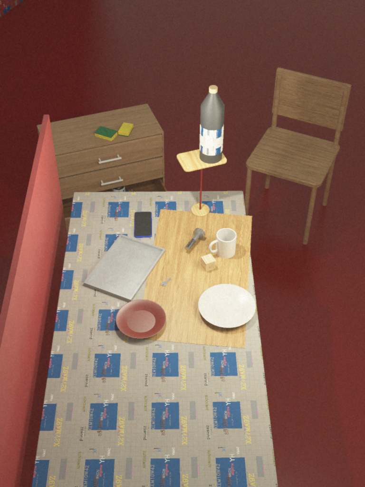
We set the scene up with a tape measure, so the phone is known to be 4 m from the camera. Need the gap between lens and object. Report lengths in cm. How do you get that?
Distance = 400.0 cm (given)
No estimate is needed, so the answer is 400.0 cm.
